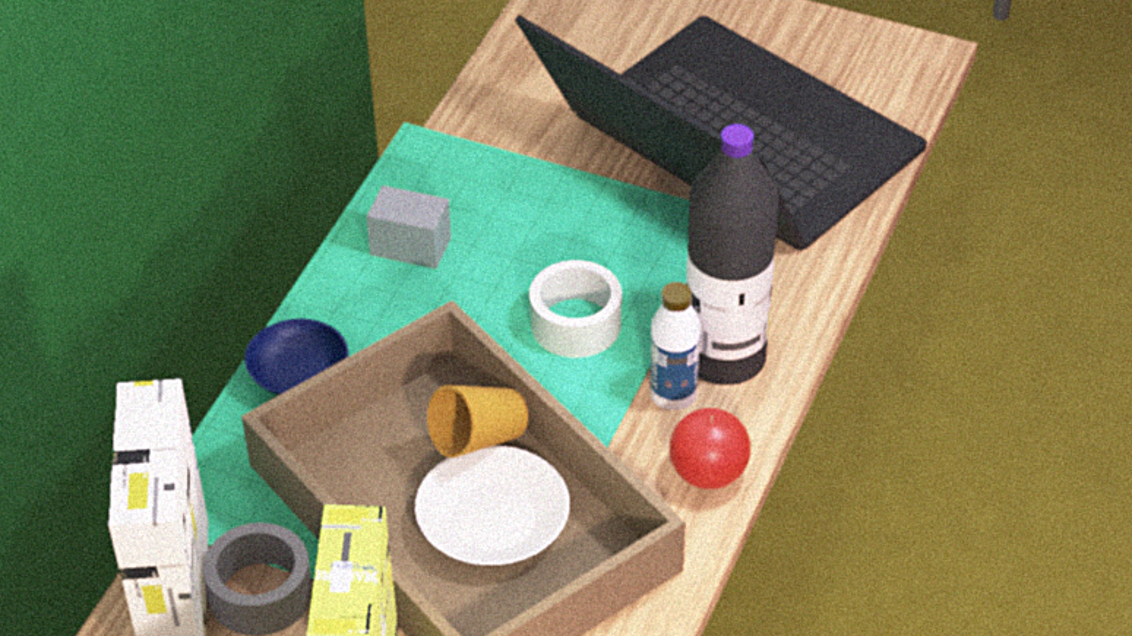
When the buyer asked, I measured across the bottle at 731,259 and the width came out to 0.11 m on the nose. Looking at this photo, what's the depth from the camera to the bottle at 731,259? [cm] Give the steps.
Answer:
Real size ≈ 11.0 cm (given)
Edges: (687, 253), (773, 256)
Apparent size = √((773 - 687)² + (256 - 253)²) = 86 px
Focal length ≈ 2440 px
Depth = focal length × real size / apparent size = 2440 × 11.0 / 86 = 312.1 cm
